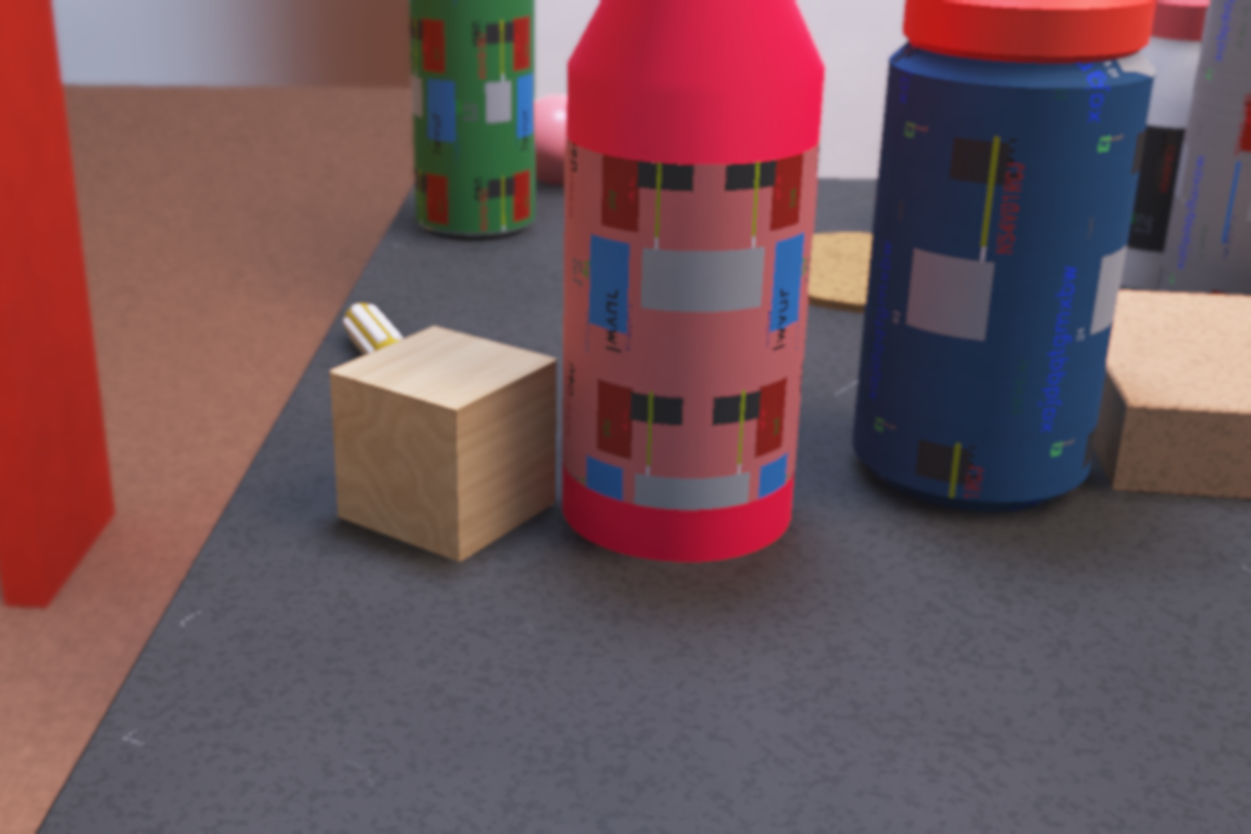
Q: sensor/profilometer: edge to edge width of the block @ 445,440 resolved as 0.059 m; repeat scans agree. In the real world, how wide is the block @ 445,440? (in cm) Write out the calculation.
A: Physical size ≈ 5.9 cm (as stated)
Answer: 5.9 cm
